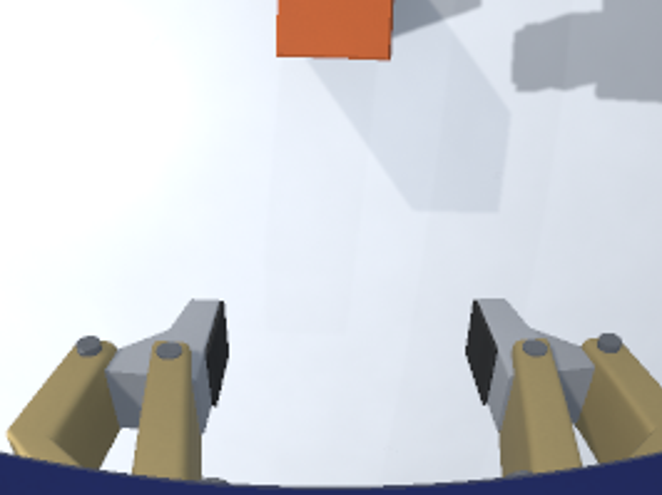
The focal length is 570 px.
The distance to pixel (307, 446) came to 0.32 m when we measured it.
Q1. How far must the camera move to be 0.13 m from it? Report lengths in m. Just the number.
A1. 0.19

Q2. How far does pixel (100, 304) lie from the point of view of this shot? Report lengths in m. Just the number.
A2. 0.281

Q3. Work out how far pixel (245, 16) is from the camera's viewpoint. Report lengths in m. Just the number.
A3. 0.216

